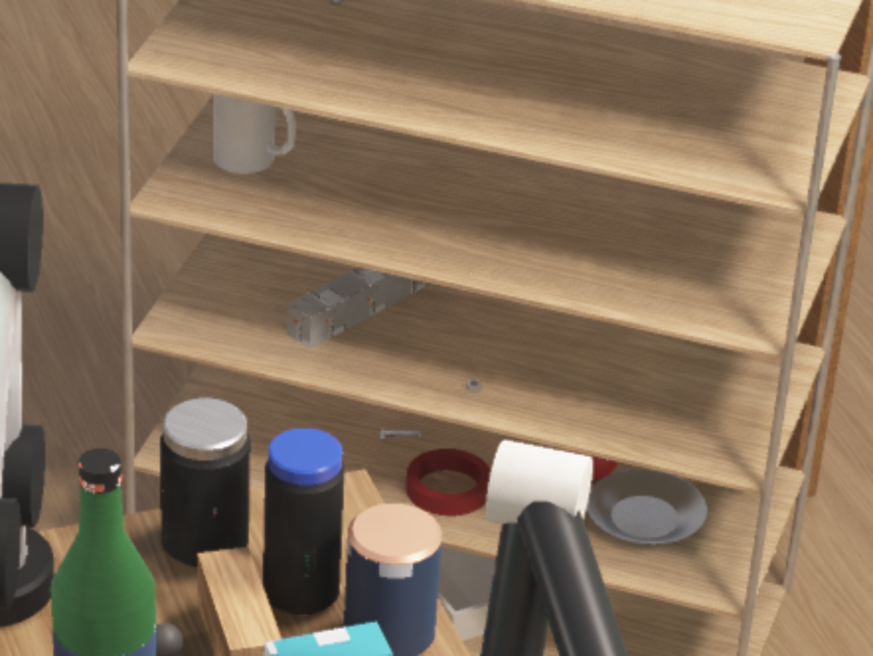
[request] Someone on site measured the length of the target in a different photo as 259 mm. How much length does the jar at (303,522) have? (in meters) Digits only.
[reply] 0.15
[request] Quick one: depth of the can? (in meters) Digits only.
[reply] 2.37
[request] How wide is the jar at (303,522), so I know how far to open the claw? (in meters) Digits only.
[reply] 0.06
